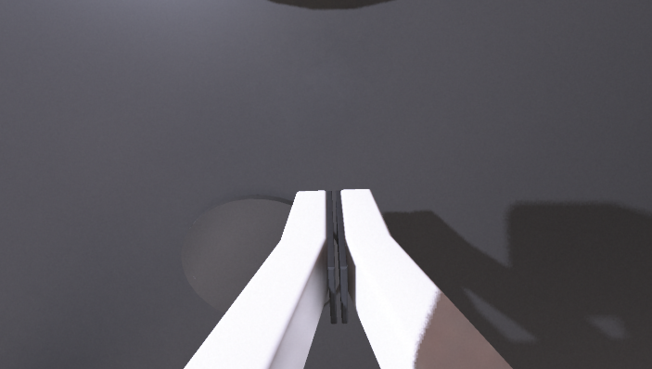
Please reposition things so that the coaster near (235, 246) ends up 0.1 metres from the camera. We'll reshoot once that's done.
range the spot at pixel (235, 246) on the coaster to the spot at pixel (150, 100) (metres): 0.08
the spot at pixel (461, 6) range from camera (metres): 0.11
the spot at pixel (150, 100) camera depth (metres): 0.13
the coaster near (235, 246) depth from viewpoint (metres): 0.16
